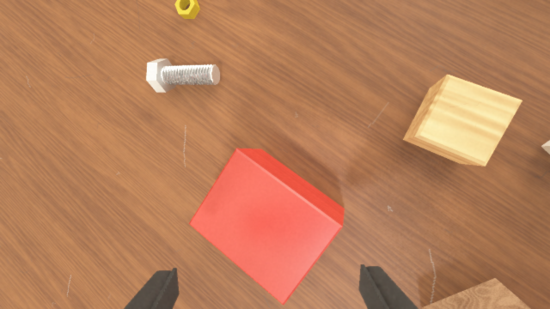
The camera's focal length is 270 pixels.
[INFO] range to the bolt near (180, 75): 164 mm
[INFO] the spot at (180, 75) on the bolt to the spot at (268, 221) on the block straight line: 105 mm
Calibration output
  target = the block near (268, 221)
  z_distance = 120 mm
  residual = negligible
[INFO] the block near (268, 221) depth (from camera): 120 mm
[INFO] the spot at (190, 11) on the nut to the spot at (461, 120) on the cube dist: 160 mm
